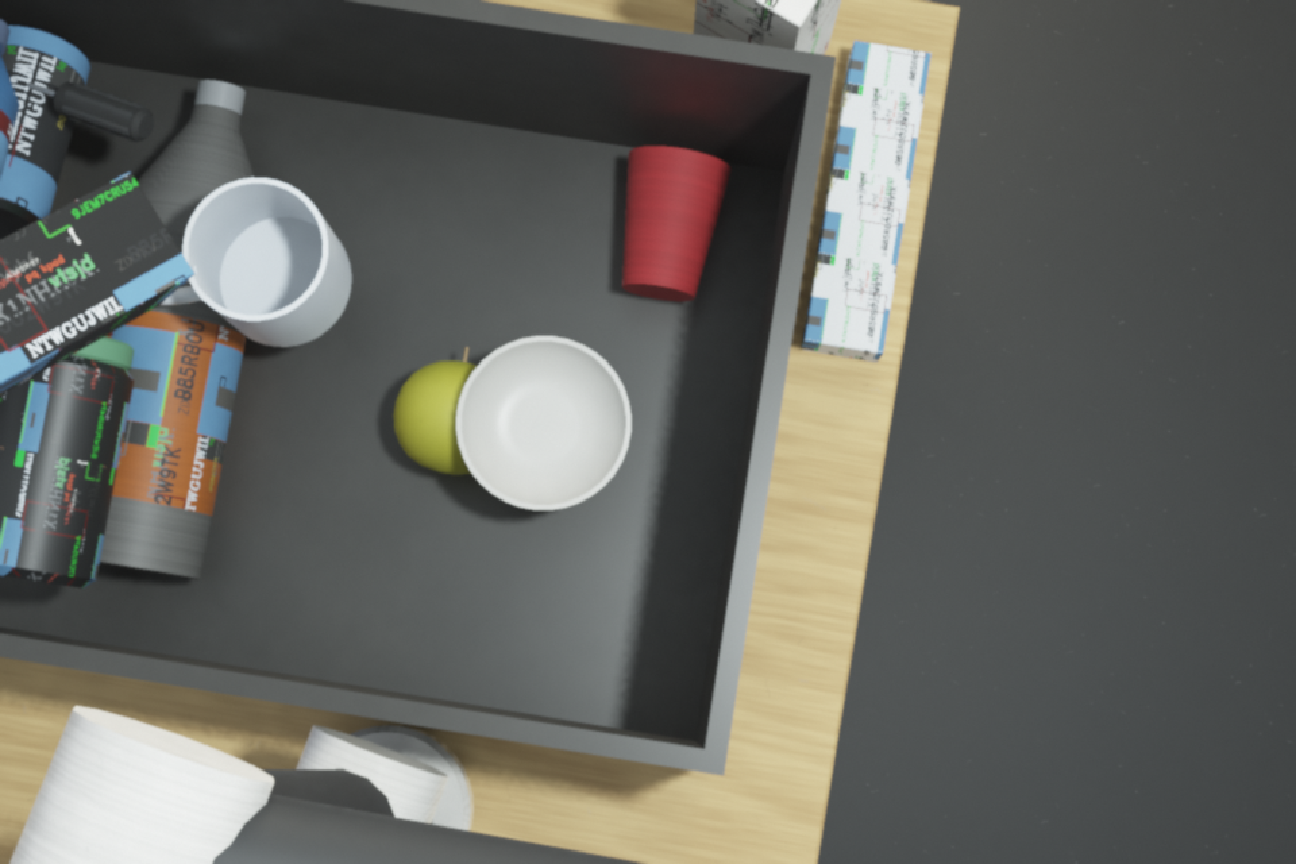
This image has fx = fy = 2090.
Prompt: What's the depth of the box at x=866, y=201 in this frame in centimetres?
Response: 133.9 cm

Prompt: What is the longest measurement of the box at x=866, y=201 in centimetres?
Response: 20.5 cm

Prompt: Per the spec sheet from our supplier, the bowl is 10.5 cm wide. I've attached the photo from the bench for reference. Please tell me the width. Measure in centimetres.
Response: 10.5 cm

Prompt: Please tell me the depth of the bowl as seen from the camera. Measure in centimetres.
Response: 128.9 cm

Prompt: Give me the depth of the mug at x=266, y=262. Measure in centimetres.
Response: 128.5 cm

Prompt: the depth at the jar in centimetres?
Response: 119.6 cm

